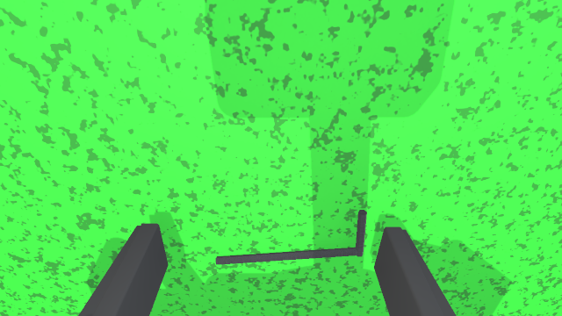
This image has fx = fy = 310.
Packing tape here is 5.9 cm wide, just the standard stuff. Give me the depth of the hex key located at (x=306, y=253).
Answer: Roughly 11.6 cm from the viewpoint.
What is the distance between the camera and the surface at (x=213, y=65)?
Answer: 8.2 cm or so.
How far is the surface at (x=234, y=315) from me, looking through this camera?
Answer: Approximately 13.7 cm.
